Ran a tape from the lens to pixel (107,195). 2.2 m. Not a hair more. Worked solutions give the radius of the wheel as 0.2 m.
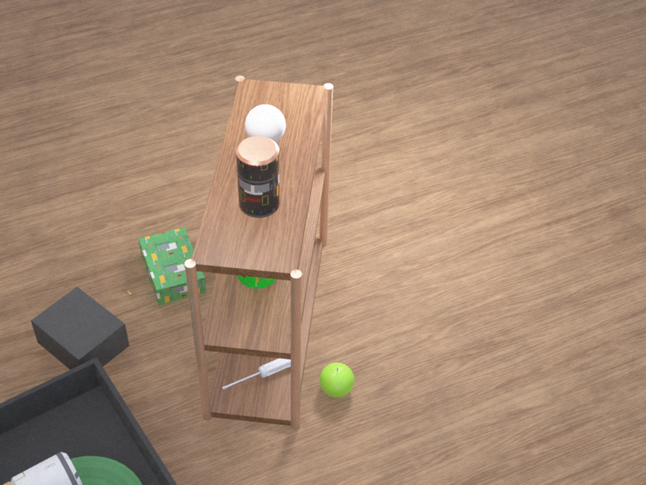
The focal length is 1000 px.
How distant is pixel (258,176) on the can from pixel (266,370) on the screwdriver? 0.48 m
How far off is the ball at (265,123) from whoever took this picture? 1.65 m.
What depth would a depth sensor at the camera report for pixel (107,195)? 2.2 m from the camera.
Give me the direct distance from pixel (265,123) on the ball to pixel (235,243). 0.23 m
